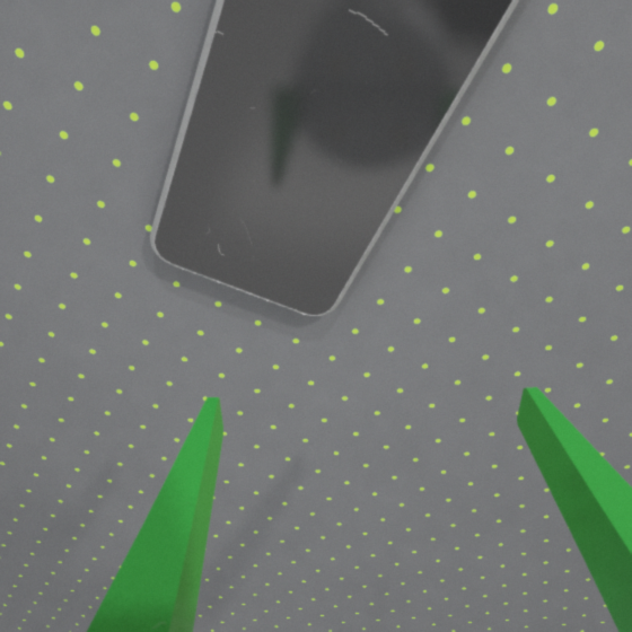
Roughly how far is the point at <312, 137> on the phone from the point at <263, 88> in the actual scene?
Roughly 1.8 centimetres
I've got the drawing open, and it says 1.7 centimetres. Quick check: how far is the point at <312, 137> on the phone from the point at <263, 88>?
1.7 centimetres
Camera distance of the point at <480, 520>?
Roughly 26.1 centimetres
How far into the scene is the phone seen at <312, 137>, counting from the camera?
Roughly 14.2 centimetres
